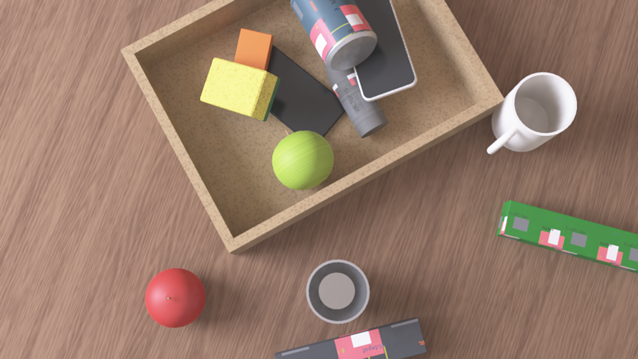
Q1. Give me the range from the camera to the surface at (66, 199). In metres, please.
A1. 1.001 m or so.

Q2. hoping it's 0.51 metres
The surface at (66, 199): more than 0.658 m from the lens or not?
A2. yes

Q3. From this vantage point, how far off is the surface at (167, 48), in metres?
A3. Looks like 0.992 m.

